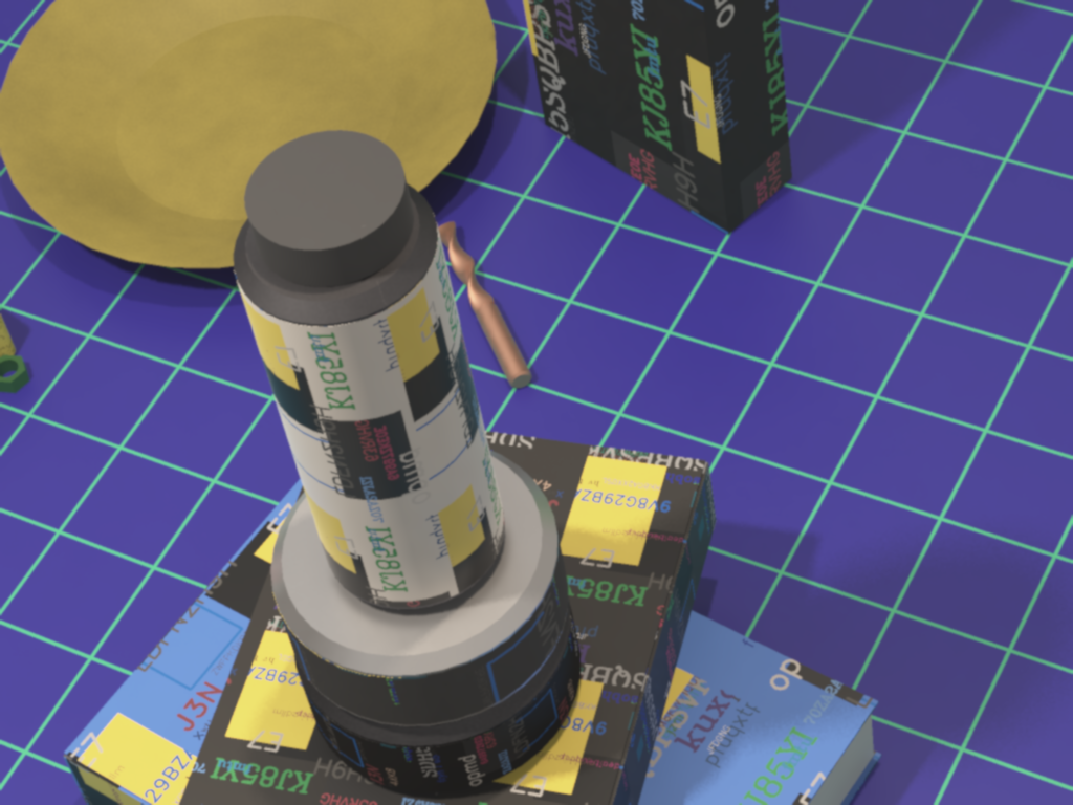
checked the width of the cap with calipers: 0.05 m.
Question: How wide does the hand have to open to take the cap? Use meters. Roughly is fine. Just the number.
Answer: 0.05

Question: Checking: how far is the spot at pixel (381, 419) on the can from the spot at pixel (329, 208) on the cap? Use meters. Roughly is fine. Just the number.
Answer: 0.08

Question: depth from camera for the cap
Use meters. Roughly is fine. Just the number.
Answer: 0.86

